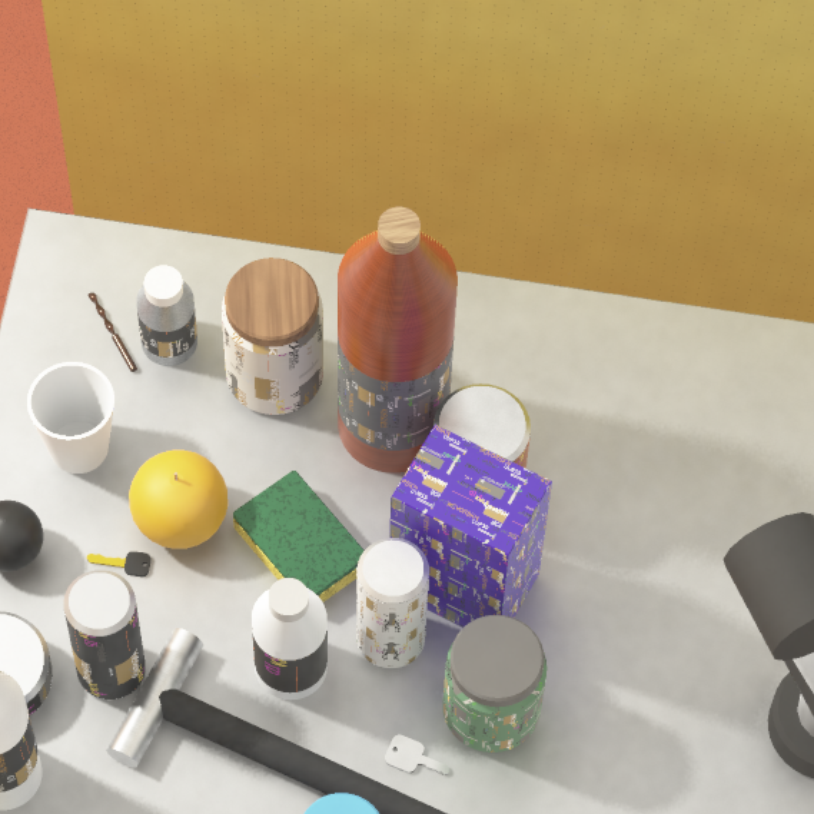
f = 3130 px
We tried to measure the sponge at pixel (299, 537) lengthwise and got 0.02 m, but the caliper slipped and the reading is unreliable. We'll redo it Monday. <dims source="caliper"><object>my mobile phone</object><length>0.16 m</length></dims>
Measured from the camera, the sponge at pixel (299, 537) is 2.43 m away.
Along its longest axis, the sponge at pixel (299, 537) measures 0.1 m.
